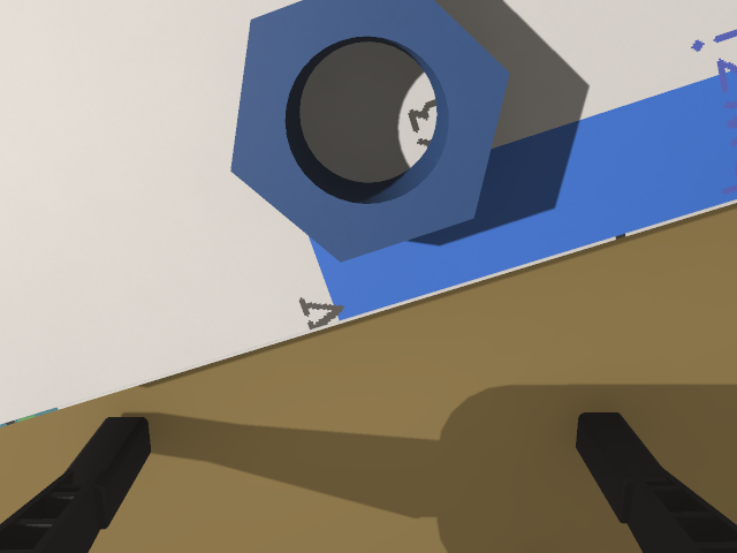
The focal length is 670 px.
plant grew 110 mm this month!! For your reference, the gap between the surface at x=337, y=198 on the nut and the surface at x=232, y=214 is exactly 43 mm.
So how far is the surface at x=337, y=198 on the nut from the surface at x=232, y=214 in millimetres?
43 mm
